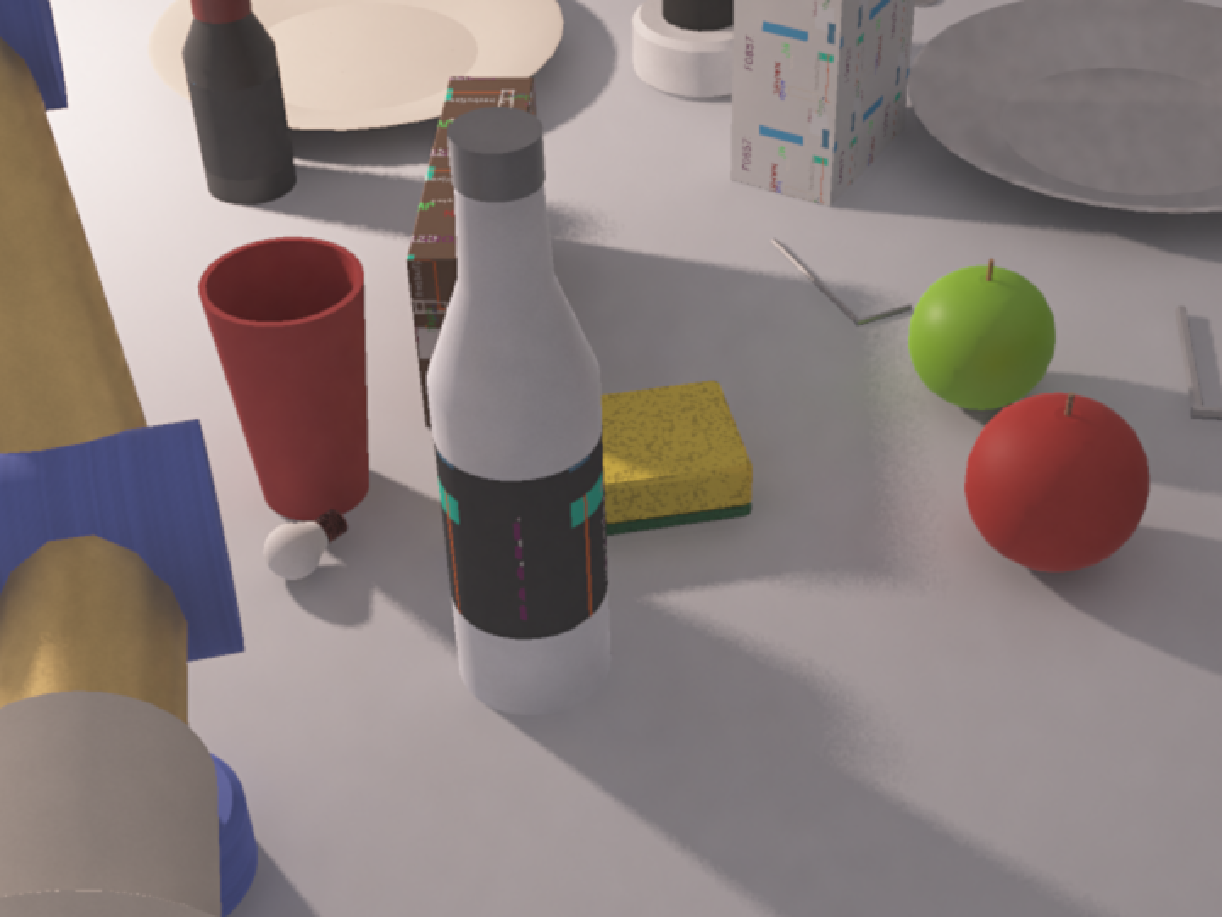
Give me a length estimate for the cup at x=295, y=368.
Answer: 11.7 cm
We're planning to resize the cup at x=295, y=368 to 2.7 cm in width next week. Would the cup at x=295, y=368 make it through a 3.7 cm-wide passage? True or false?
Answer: false
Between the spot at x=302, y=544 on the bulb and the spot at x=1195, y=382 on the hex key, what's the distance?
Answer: 41.6 cm
